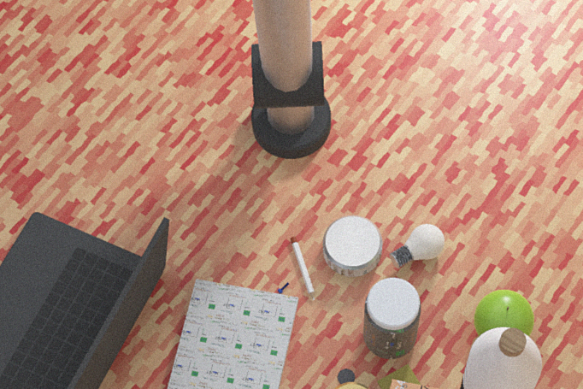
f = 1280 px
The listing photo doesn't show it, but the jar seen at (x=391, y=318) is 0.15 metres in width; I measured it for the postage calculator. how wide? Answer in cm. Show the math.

Physical span ~ 15.0 cm, as given
There's nothing to calculate: the width is 15.0 cm.
